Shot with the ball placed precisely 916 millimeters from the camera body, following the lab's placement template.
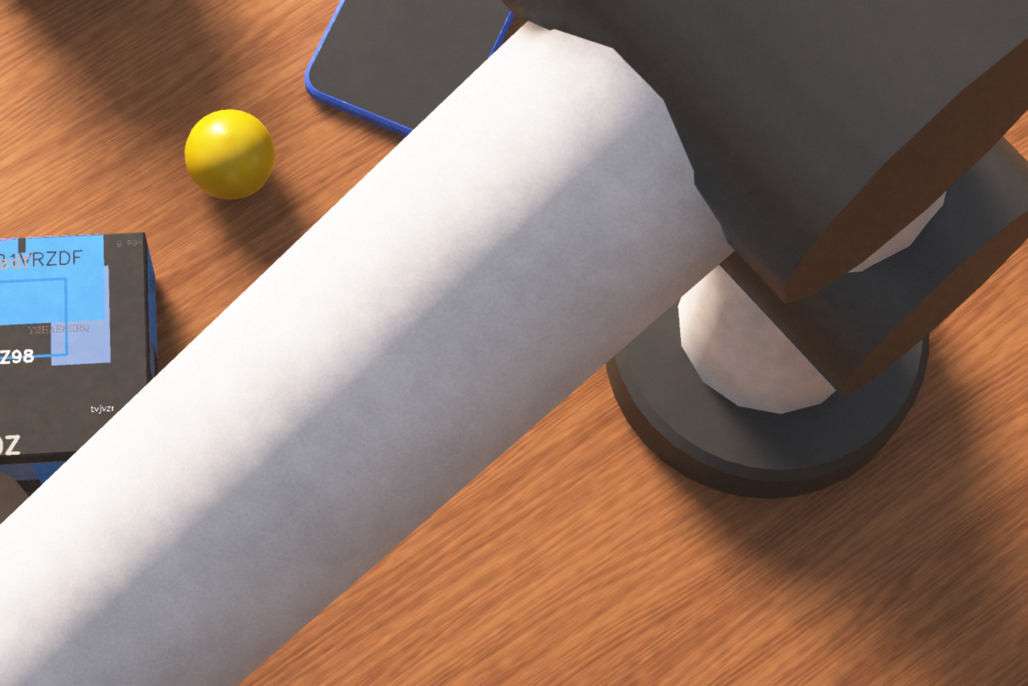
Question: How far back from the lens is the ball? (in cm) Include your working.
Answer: Depth ≈ 91.6 cm (as stated)
There's nothing to calculate: the depth is 91.6 cm.
